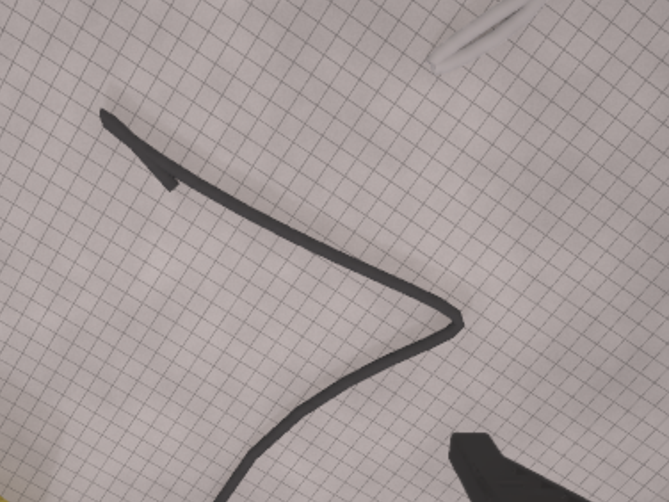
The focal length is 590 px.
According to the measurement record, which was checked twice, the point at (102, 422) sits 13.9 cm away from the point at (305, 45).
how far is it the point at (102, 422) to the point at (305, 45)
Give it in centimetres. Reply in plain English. The 3D distance between the point at (102, 422) and the point at (305, 45) comes to 13.9 cm.
